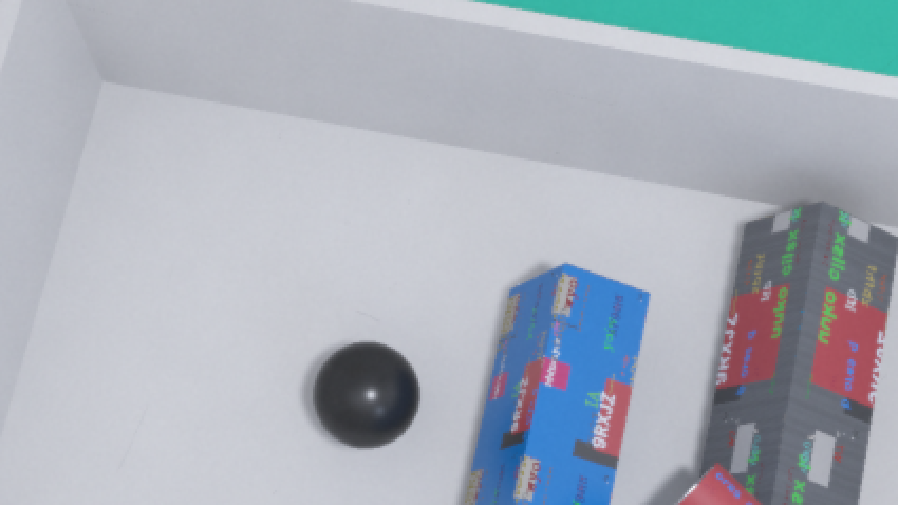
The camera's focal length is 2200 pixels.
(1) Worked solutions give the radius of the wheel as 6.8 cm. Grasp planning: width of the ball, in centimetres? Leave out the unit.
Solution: 3.8
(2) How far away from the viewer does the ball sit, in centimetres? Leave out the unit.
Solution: 79.2
